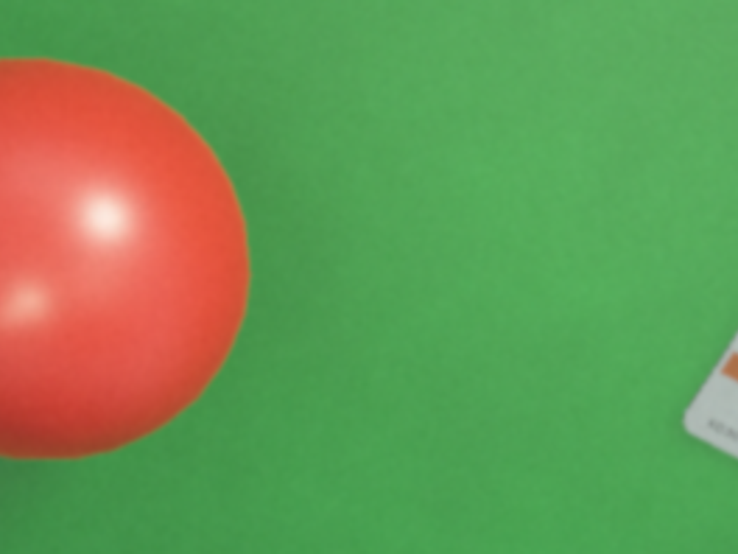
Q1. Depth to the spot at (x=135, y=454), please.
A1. 23.7 cm

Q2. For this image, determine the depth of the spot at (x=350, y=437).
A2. 23.1 cm

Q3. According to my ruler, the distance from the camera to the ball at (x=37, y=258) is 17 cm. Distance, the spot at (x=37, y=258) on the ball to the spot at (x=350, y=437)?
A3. 8 cm

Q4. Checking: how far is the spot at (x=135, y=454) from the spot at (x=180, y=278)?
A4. 7.1 cm

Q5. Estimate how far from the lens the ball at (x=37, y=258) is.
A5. 17 cm

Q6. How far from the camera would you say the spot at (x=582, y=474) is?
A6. 23.1 cm

